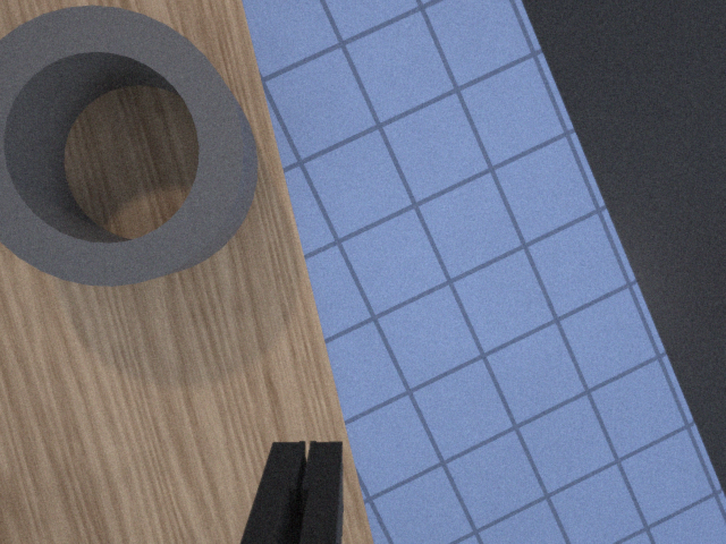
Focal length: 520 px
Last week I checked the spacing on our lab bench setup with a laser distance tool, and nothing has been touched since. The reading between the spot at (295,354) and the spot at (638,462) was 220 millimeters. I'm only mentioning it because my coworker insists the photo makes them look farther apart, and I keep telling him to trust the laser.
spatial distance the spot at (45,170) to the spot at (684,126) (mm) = 1380
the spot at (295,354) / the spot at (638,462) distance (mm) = 220
